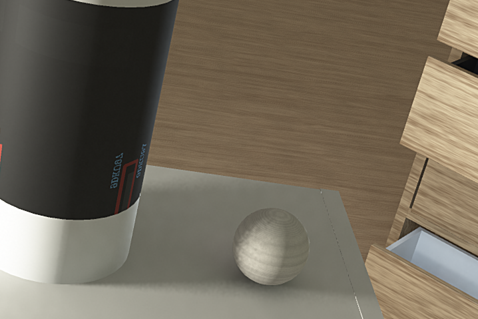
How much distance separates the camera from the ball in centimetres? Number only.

59.8

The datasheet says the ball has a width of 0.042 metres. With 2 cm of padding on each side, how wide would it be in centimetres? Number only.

8.2

